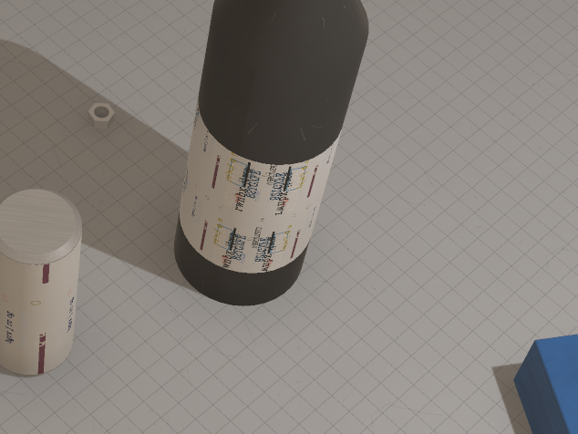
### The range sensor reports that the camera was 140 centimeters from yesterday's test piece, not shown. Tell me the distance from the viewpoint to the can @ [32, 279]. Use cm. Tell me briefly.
It's about 90.4 centimeters away.

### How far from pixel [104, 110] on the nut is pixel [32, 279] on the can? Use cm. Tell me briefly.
About 24.5 centimeters apart.

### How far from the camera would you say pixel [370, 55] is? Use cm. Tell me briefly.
Somewhere near 119.6 centimeters.

